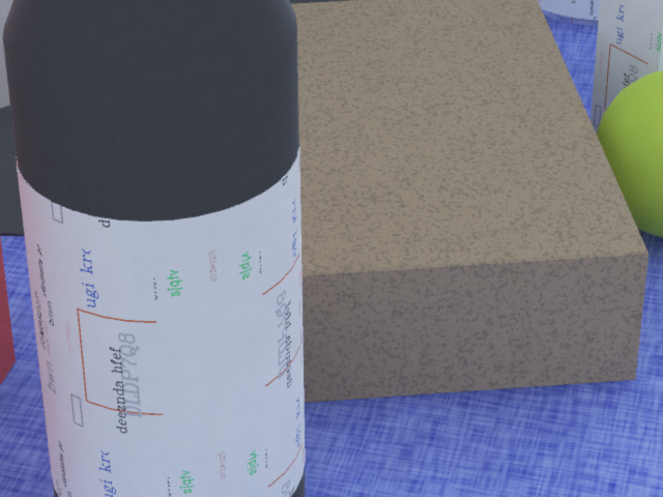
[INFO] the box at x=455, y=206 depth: 0.66 meters.
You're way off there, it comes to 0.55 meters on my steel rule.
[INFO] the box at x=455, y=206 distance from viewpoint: 0.55 meters.
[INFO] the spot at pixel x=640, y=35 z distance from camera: 0.63 meters.
